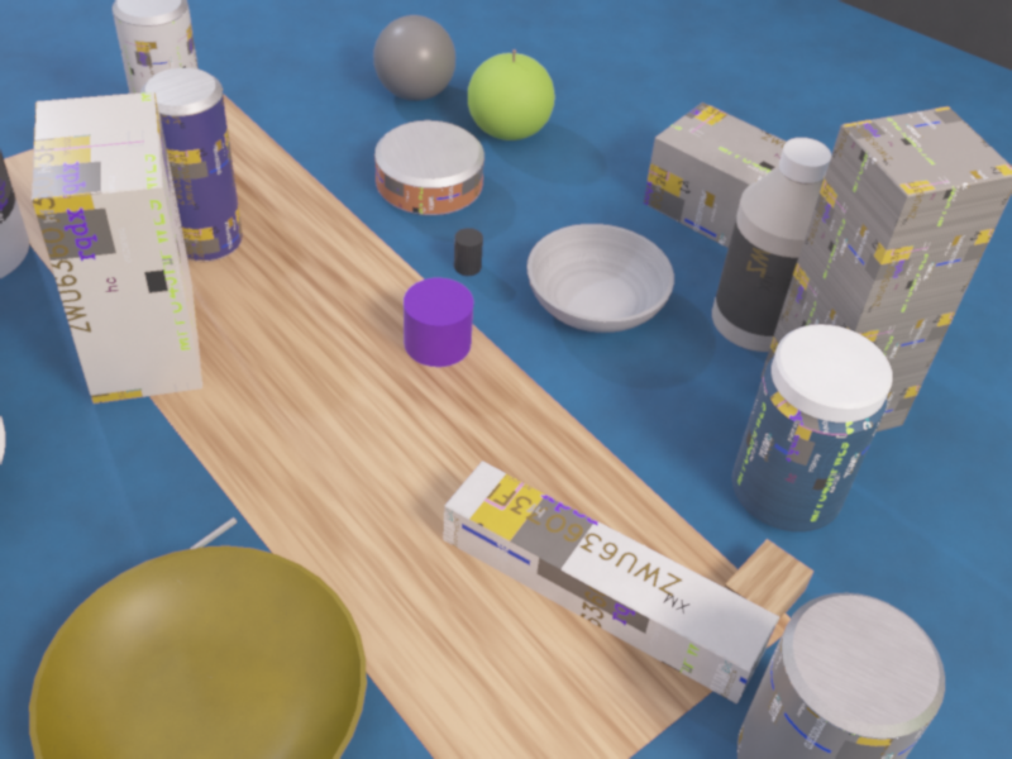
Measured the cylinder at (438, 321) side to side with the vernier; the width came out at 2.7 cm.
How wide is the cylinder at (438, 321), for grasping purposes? 2.7 cm wide.
